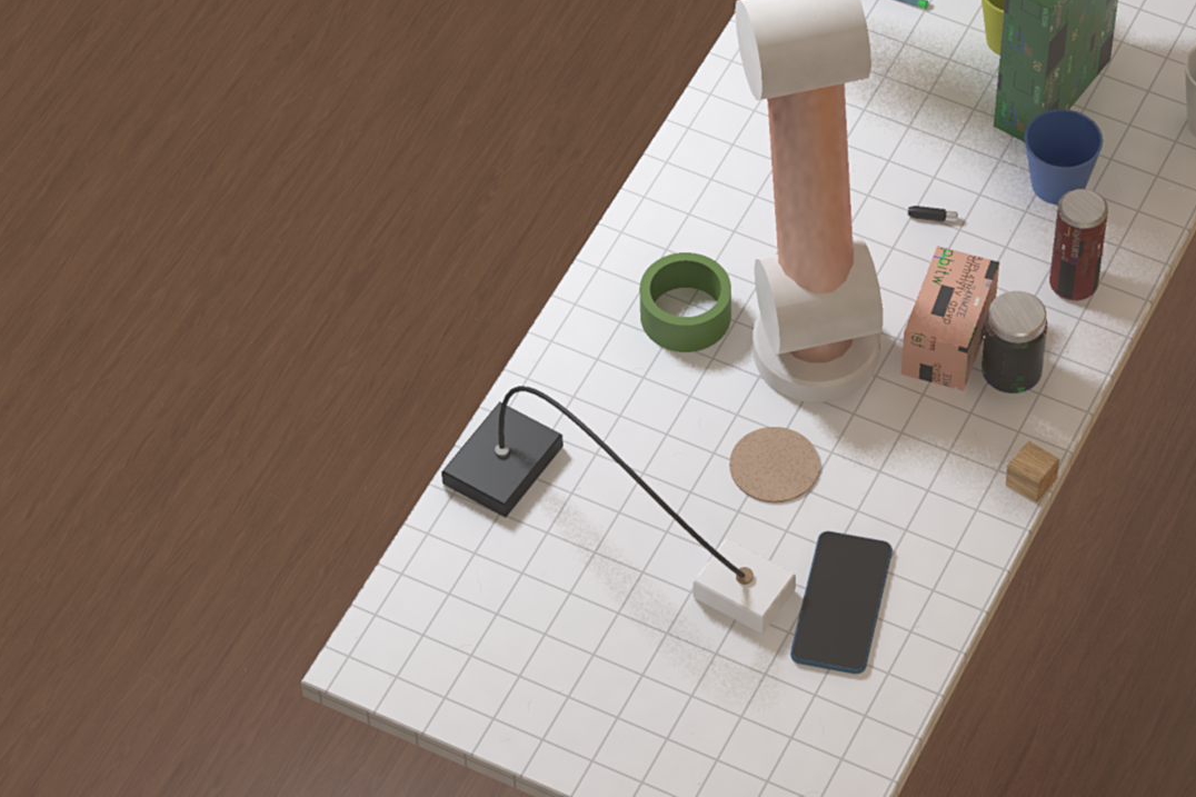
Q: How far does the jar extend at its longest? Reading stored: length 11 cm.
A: 11 cm.
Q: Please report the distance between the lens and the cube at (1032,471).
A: 373 cm.
